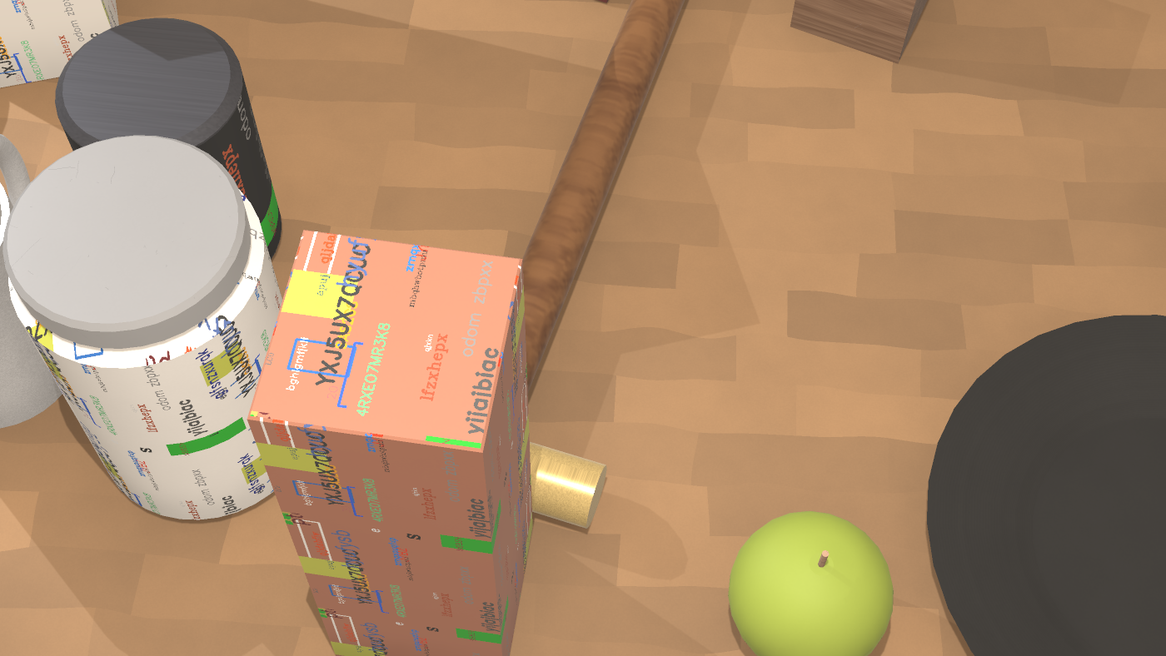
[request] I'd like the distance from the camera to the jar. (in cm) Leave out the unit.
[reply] 50.5
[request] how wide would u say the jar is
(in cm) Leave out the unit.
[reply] 8.7
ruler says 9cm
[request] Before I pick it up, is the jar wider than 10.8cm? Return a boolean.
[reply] False
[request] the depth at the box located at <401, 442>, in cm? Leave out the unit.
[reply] 44.1
